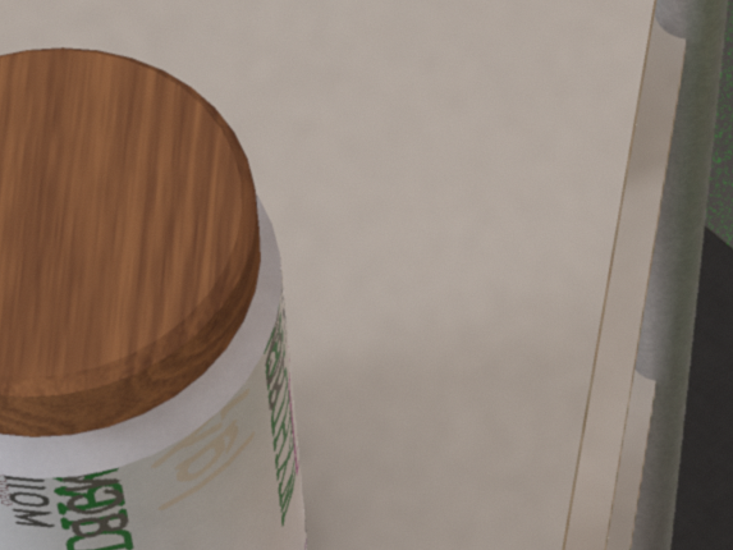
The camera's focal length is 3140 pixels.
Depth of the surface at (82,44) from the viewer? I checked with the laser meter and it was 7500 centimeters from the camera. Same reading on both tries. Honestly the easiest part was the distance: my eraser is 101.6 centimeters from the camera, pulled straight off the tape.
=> 7500 centimeters can't be right. It looks like about 61 centimeters.
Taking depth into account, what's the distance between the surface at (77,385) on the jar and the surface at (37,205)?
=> Around 3.1 centimeters.
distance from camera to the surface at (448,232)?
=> Around 58.3 centimeters.
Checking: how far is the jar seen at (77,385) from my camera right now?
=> Around 43.7 centimeters.
